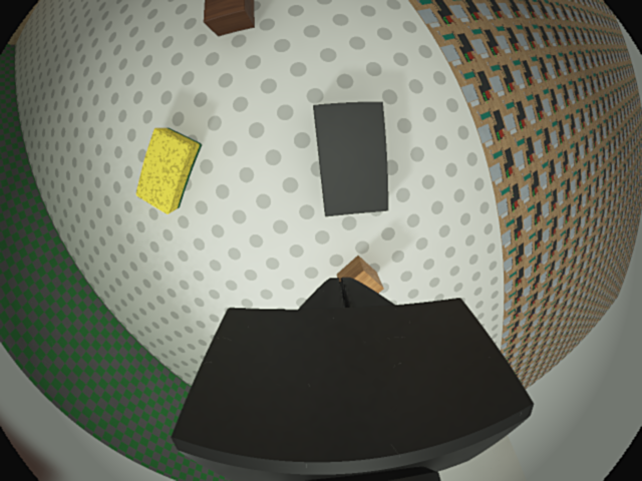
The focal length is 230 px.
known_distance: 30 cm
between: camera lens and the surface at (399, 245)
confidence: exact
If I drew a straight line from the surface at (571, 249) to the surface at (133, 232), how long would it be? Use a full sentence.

A straight line from the surface at (571, 249) to the surface at (133, 232) would be 269.9 cm long.

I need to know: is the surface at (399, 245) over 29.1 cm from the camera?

Yes

